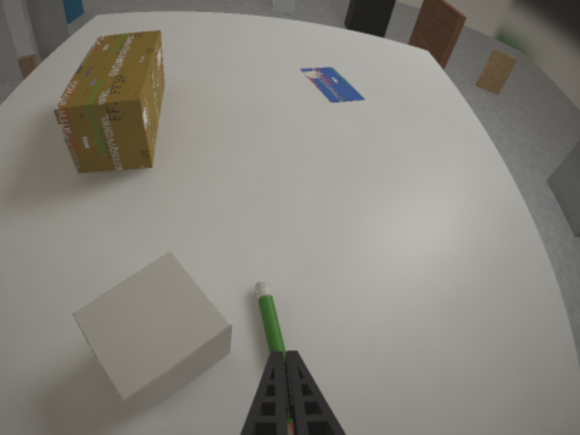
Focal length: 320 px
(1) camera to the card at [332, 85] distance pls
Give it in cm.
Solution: 39.8 cm
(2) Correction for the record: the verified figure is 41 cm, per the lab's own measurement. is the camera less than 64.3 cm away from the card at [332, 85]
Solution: yes
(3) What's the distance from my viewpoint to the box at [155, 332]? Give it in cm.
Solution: 13.2 cm
